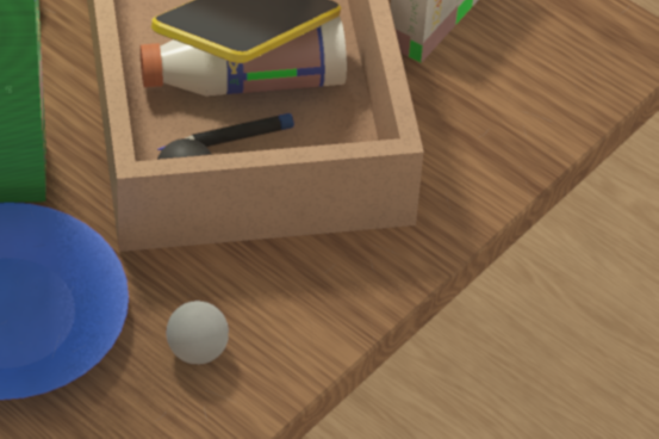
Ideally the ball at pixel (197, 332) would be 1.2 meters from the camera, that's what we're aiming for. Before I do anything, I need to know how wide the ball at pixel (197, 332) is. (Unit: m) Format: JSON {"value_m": 0.04}
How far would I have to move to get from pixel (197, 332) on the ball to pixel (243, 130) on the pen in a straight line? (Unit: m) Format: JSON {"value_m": 0.19}
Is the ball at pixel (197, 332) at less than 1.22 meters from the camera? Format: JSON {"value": false}
